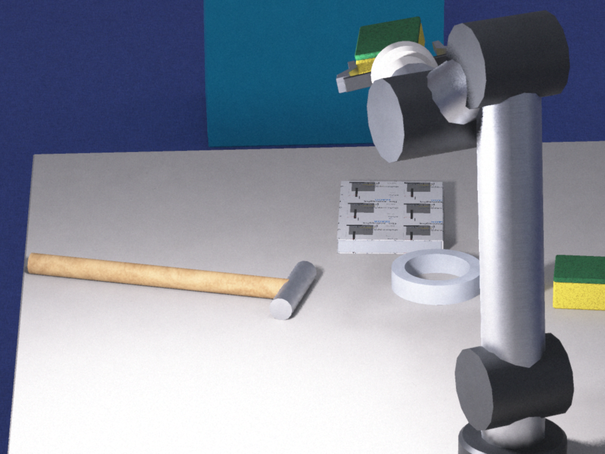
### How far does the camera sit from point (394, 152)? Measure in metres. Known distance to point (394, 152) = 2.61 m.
2.61 m

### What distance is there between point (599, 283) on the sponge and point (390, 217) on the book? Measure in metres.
0.29 m

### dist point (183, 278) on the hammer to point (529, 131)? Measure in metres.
0.58 m

